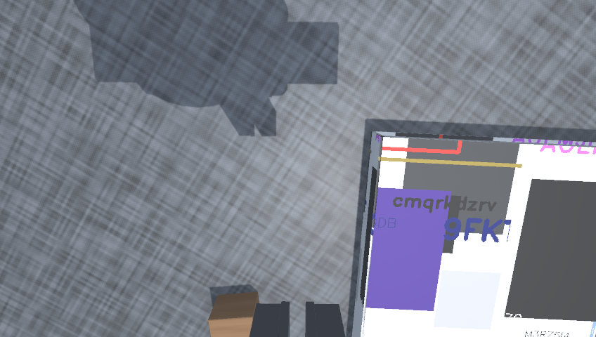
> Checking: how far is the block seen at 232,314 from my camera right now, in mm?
It's roughly 189 mm from the lens.
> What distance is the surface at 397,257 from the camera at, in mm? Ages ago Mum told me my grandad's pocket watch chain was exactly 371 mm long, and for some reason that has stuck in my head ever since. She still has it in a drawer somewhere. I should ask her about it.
Around 177 mm.
